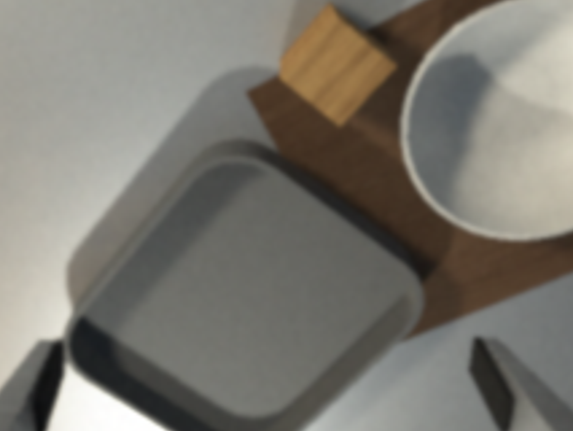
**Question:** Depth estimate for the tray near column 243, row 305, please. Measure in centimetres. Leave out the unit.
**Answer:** 50.3

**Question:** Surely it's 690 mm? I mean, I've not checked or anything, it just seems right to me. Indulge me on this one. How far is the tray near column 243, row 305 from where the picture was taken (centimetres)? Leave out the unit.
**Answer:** 50.3

